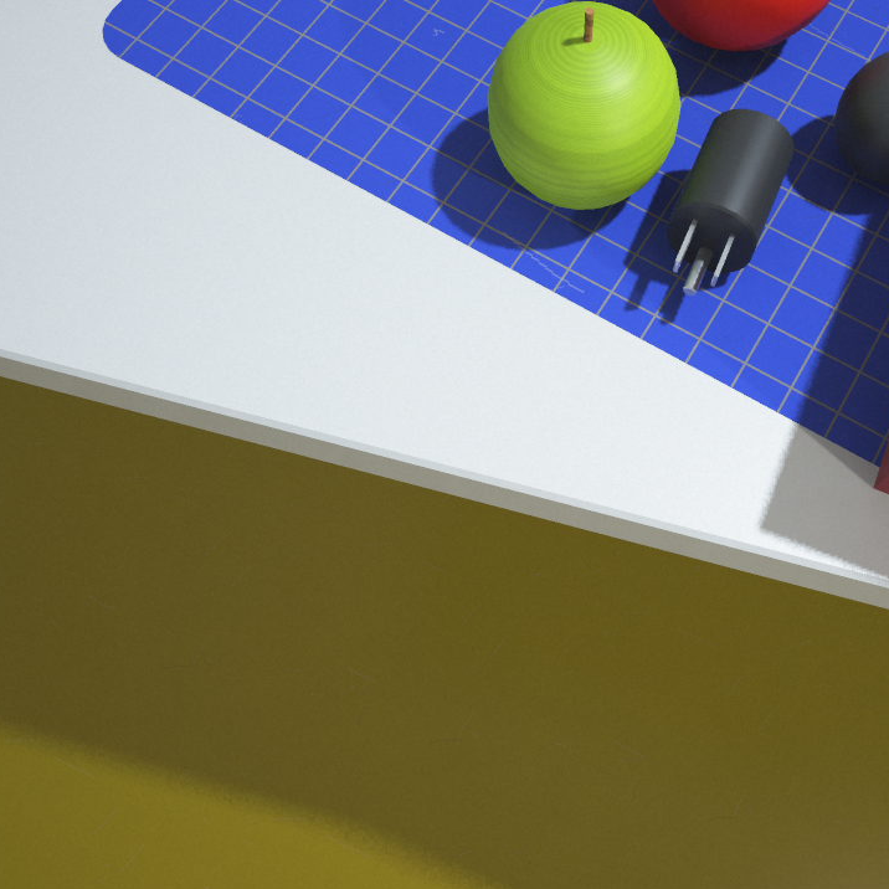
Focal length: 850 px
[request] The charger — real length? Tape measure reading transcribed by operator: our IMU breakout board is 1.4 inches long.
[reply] 2.4 inches
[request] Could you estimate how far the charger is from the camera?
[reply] 10.3 inches
